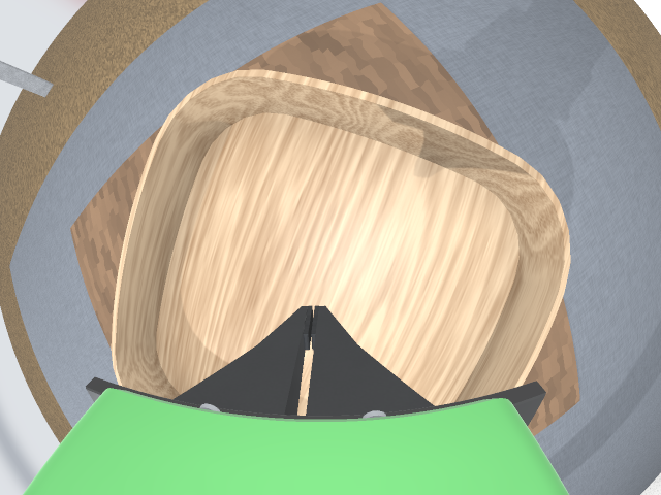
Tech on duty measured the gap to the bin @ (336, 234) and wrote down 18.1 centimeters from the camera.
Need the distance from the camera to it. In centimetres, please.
18.1

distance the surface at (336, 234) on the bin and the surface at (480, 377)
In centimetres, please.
14.8

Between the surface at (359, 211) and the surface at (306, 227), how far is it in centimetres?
3.8

